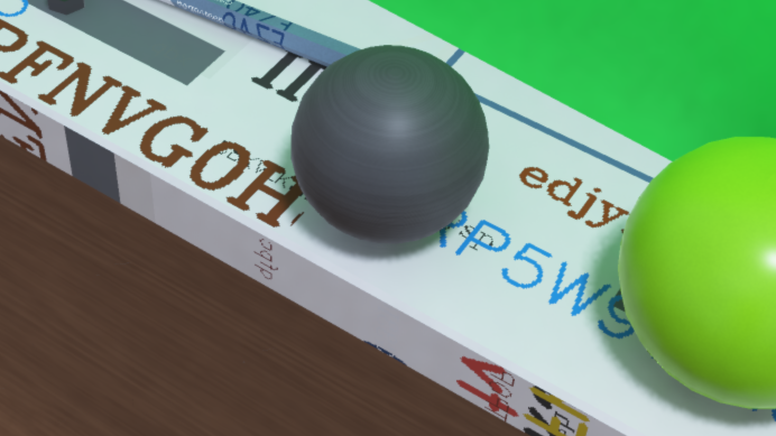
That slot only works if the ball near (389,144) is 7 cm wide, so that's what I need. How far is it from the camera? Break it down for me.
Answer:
Physical size ≈ 5.9 cm
Opposite edges: (291, 144), (488, 144)
Size in the image = 488 − 291 = 197 px
Focal length ≈ 1380 px
Depth = focal length × physical size ÷ size in the image = 1380 × 5.9 ÷ 197 = 41.3 cm
